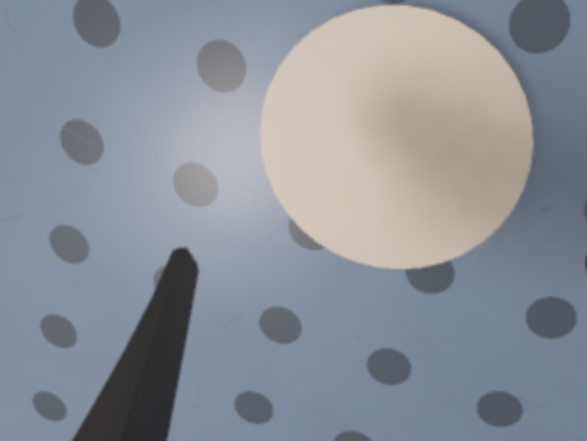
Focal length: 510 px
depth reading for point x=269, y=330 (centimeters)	25
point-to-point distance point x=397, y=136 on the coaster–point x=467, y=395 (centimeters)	13
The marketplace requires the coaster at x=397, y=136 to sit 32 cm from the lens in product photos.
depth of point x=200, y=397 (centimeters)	28
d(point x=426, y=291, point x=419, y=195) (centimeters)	5
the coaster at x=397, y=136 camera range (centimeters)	19
